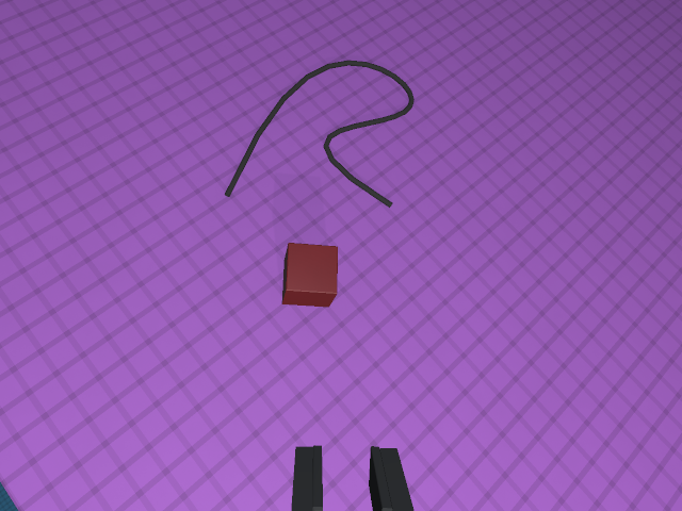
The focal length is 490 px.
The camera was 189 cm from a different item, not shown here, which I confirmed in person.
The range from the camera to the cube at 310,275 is 35.2 cm.
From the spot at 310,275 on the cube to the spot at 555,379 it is 21.5 cm.
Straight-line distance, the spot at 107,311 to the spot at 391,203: 24.1 cm.
